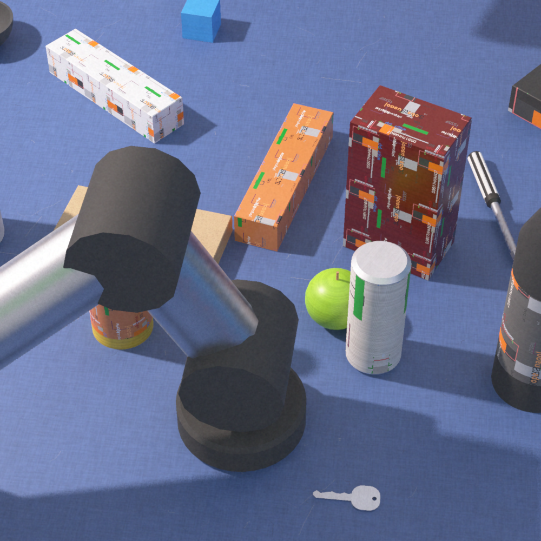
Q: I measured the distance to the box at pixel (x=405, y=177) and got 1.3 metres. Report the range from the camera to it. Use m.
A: The depth at the box at pixel (x=405, y=177) is 1.3 metres.
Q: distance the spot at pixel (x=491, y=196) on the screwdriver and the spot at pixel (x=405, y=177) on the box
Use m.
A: As the crow flies, the spot at pixel (x=491, y=196) on the screwdriver to the spot at pixel (x=405, y=177) on the box is 0.183 metres.
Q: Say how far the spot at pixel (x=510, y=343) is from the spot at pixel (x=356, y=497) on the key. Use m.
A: A straight line from the spot at pixel (x=356, y=497) on the key to the spot at pixel (x=510, y=343) would be 0.201 metres long.
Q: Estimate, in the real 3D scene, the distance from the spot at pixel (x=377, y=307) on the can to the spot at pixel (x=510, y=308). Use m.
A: From the spot at pixel (x=377, y=307) on the can to the spot at pixel (x=510, y=308) it is 0.121 metres.
